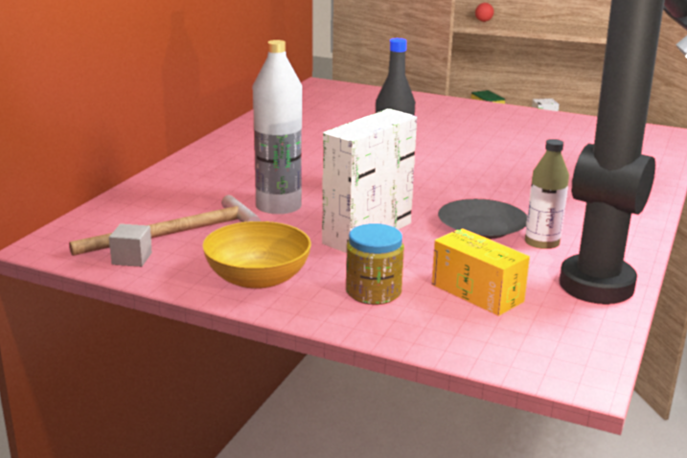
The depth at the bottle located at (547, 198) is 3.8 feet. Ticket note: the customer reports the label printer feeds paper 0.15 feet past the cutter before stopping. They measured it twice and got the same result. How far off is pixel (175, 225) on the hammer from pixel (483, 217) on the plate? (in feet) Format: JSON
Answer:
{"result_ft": 1.4}
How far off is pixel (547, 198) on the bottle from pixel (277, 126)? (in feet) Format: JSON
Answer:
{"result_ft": 1.2}
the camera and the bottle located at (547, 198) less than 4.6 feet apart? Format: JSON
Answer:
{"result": true}
